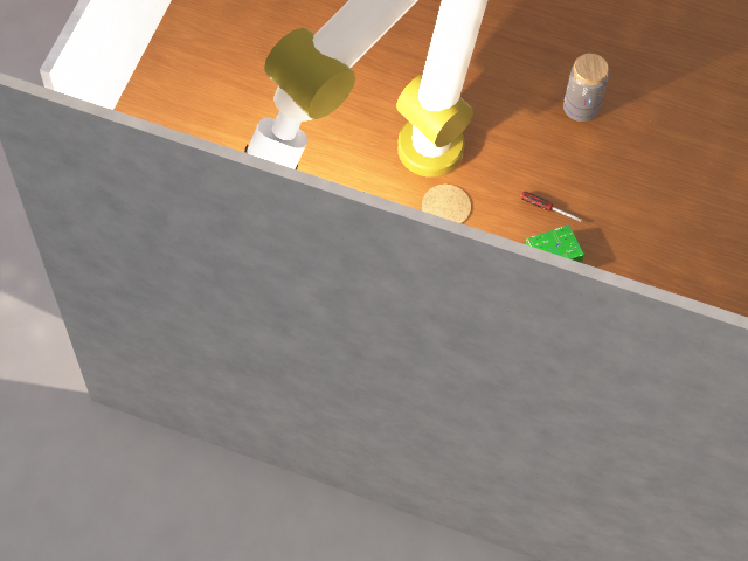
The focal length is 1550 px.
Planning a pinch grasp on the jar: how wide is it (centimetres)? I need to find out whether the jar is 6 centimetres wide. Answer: Something like 7 centimetres.
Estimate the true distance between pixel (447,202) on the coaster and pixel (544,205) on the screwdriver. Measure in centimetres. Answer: Roughly 19 centimetres in a straight line.
